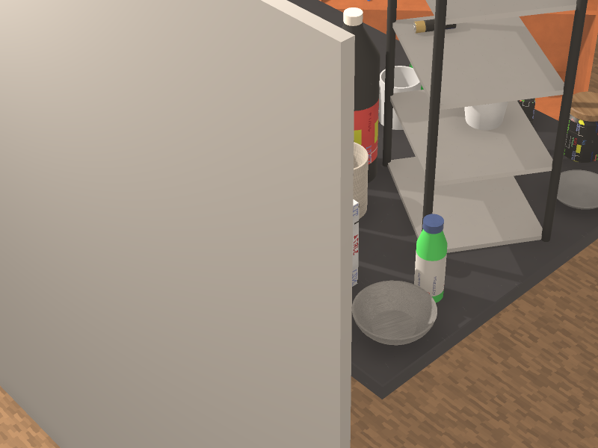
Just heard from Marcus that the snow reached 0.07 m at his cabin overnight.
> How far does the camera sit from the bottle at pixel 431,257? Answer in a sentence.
Along the camera's viewing axis, the bottle at pixel 431,257 is 1.66 m out.
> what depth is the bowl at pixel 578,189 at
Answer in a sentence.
The camera depth at the bowl at pixel 578,189 is 1.92 m.
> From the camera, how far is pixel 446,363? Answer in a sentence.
The camera sees pixel 446,363 at a depth of 2.8 m.
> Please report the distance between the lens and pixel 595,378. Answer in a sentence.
The depth of pixel 595,378 is 2.75 m.
